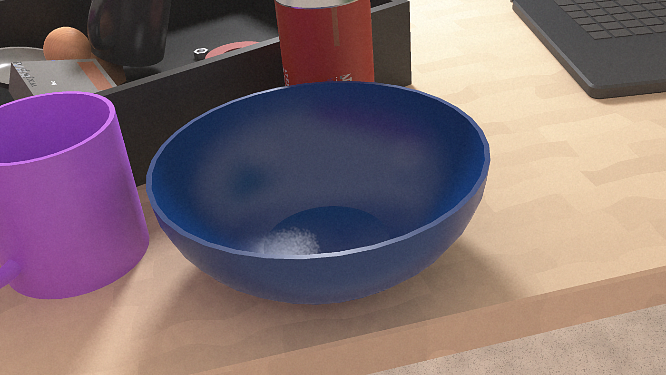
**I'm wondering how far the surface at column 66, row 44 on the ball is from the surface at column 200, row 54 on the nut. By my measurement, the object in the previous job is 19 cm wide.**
approx. 13.8 cm

